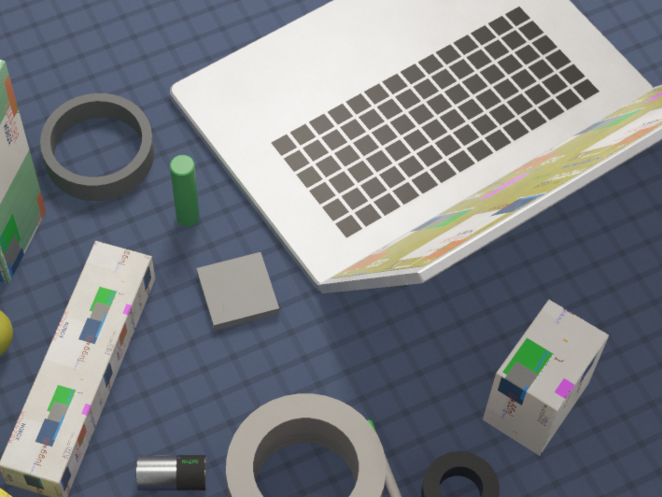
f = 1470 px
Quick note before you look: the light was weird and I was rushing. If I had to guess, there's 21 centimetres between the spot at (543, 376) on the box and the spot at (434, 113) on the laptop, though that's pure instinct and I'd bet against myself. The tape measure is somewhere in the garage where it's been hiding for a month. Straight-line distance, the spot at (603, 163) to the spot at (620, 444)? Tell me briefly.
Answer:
About 23.4 centimetres apart.
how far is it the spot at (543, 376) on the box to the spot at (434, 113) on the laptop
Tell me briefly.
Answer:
About 29.5 centimetres, straight-line.
